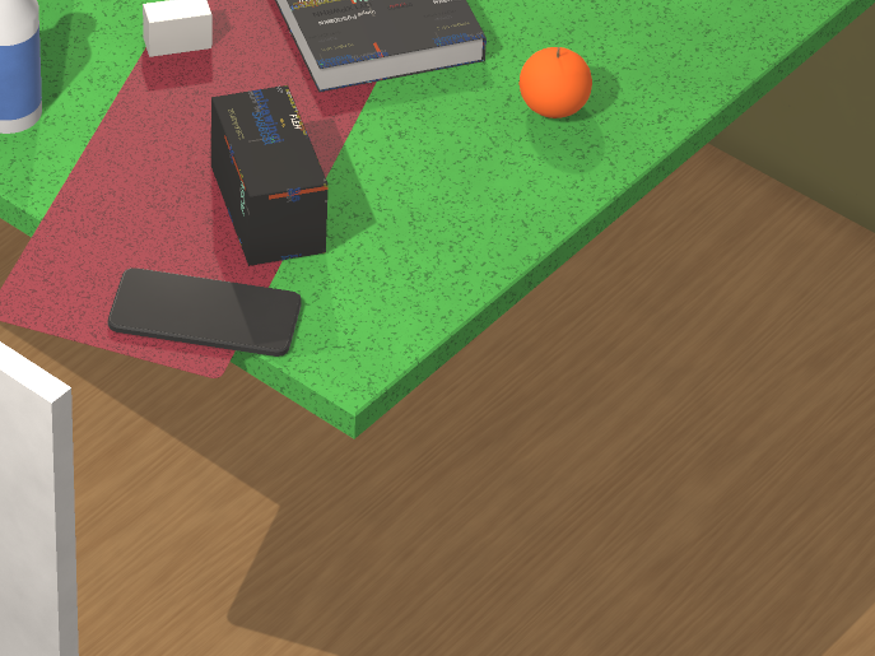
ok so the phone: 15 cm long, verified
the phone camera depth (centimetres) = 311
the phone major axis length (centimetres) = 15
